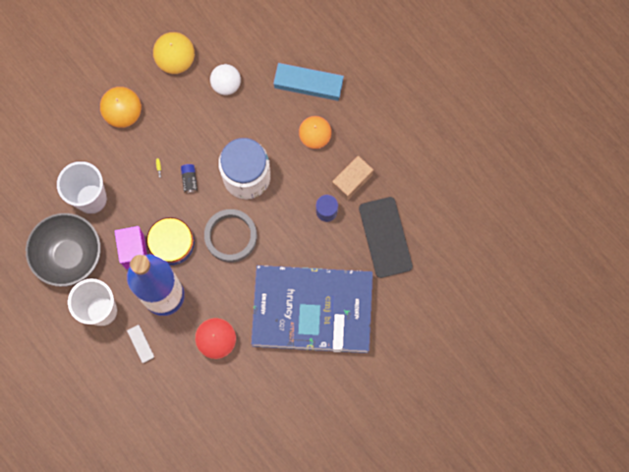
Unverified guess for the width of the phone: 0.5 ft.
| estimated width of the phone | 0.2 ft |
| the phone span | 0.5 ft |
